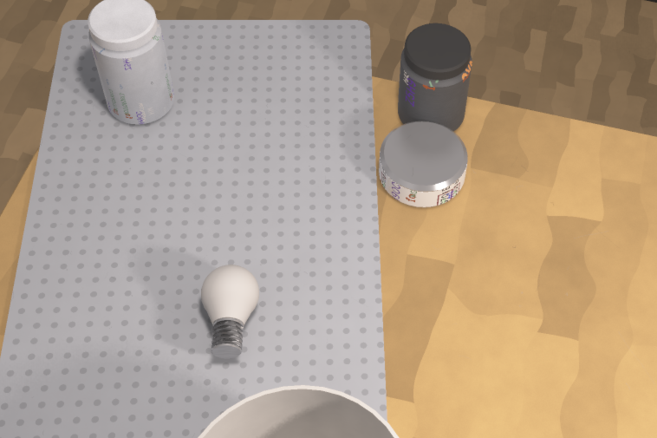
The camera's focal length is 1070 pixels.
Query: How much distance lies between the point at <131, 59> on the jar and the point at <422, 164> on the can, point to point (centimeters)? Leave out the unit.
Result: 28.5
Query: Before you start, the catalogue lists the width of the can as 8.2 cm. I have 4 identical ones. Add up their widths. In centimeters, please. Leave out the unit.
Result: 32.8
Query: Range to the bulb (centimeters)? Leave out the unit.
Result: 90.6
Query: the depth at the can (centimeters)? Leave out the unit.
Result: 102.3
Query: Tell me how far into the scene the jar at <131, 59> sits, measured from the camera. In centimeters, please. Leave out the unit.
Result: 98.2
